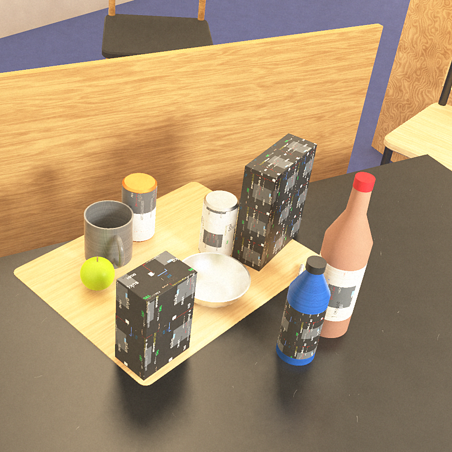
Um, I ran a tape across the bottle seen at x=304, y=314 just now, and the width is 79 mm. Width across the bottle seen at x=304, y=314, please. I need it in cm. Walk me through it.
Actual size = 7.9 cm, as given
No estimate is needed, so the answer is 7.9 cm.
